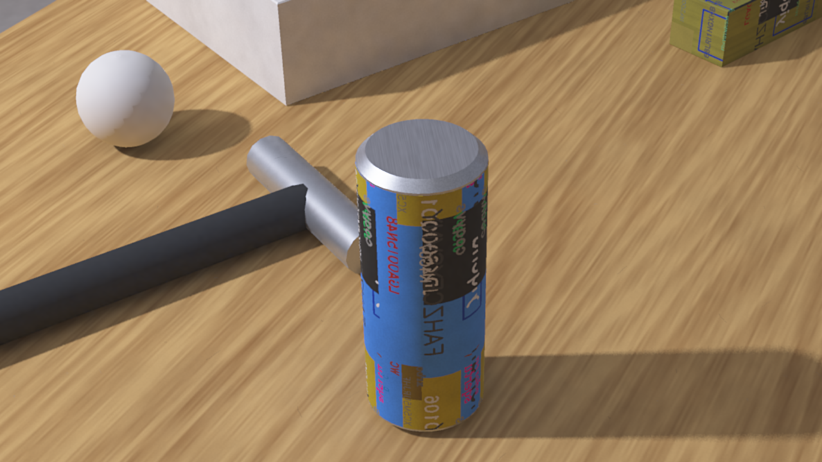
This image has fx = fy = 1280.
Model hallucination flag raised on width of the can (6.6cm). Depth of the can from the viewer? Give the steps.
Physical span ≈ 5.1 cm
Edges: (361, 275), (485, 275)
Span in pixels = 485 − 361 = 124 px
Distance from the camera = focal length × physical span ÷ span in pixels = 1280 × 5.1 ÷ 124 = 52.6 cm
